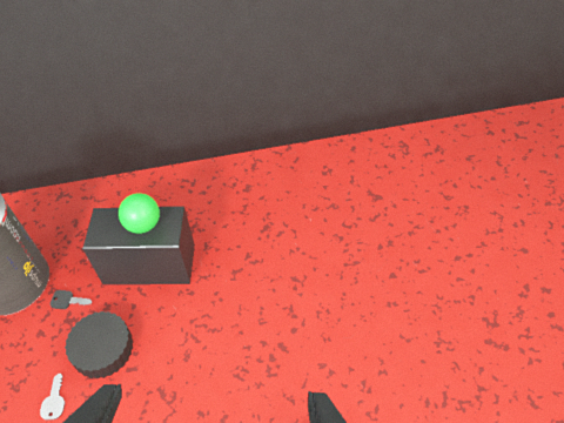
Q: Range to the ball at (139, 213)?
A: 43.6 centimetres.
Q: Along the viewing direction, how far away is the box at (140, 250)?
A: 45.6 centimetres.
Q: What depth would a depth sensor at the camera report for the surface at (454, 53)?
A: 72.9 centimetres.
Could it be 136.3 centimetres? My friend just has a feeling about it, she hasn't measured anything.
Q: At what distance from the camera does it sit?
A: 72.9 centimetres.
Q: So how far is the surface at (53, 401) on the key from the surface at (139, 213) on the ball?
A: 17.3 centimetres.
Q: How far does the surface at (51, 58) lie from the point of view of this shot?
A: 60.4 centimetres.
